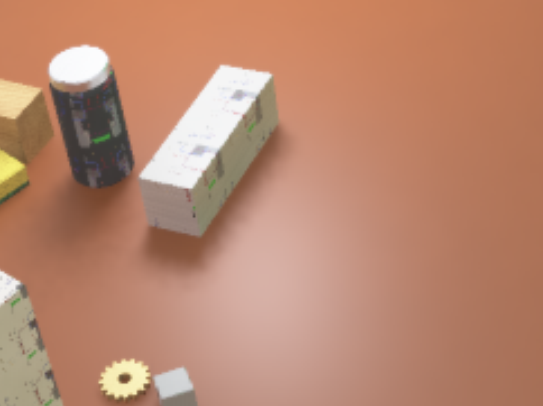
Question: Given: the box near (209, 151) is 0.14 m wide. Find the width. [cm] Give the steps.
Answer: Physical size = 14.0 cm (as stated)
Answer: 14.0 cm
